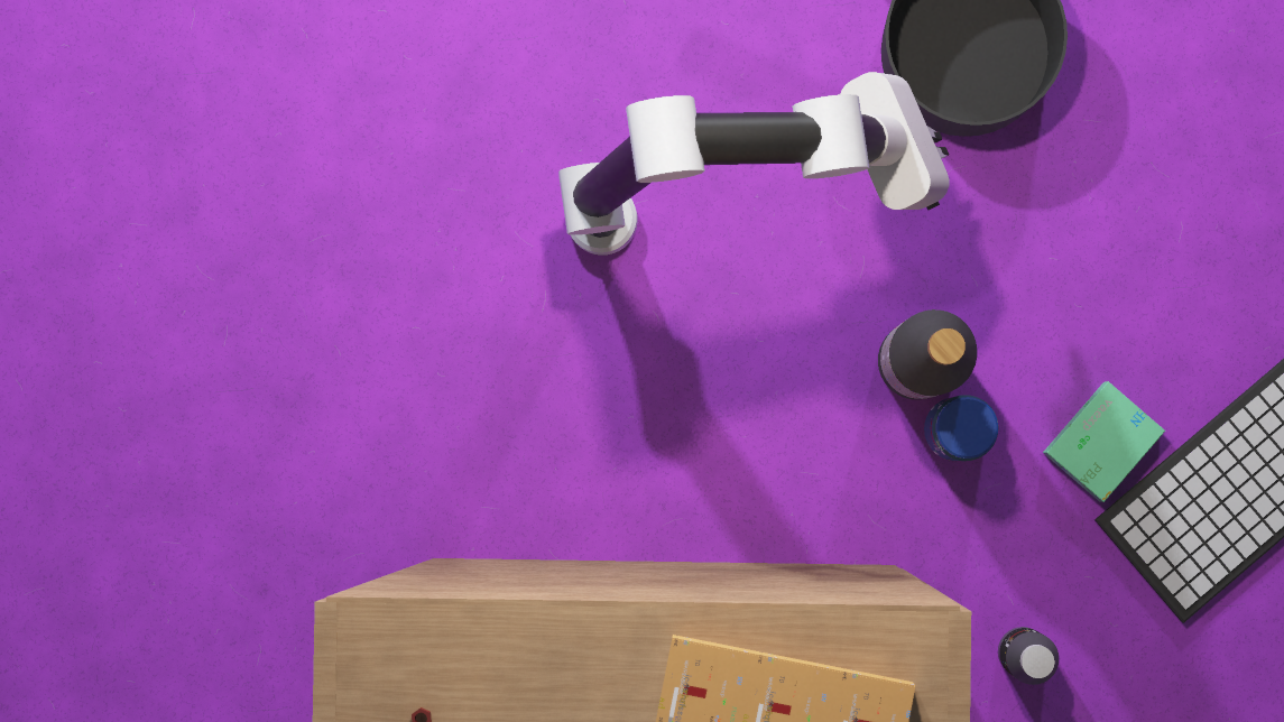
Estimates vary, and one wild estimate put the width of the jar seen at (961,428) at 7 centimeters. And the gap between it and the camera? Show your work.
Actual size ≈ 6.8 cm
Endpoints: (924, 427), (997, 427)
Size in pixels = 997 − 924 = 73 px
Focal length ≈ 2320 px
Depth = focal length × actual size / size in pixels = 2320 × 6.8 / 73 = 216.1 cm
